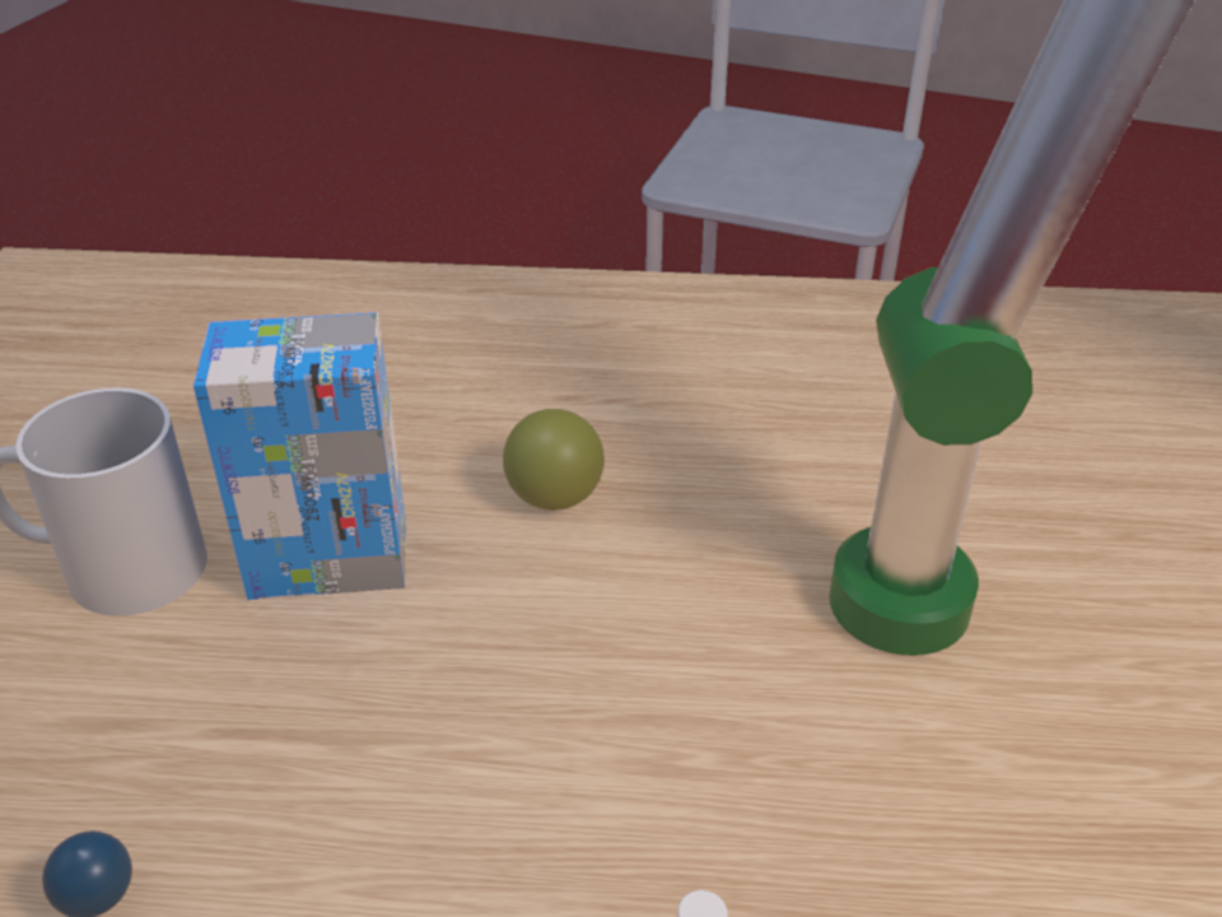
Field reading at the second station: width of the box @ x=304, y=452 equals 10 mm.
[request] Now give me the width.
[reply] That 10 mm doesn't fit this picture. I'd estimate 10 cm.
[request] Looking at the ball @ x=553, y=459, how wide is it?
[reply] 6.4 cm.
